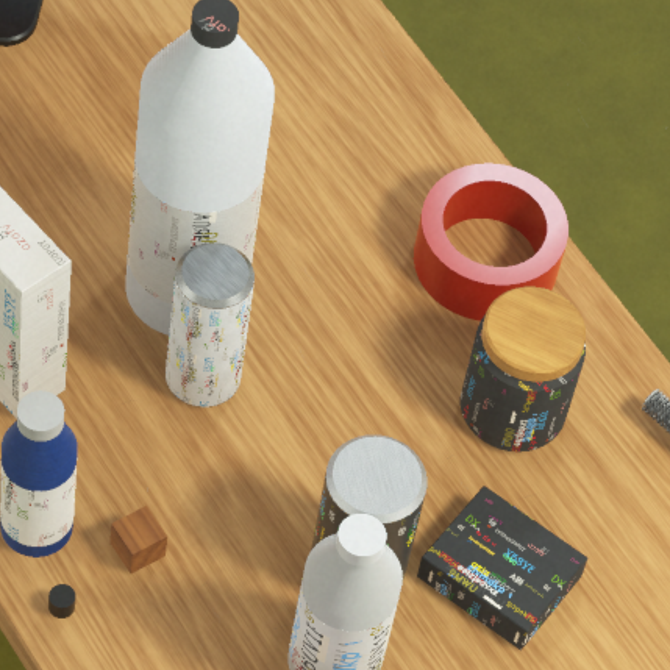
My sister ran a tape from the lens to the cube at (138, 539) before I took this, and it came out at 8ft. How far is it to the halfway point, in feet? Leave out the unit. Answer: 4
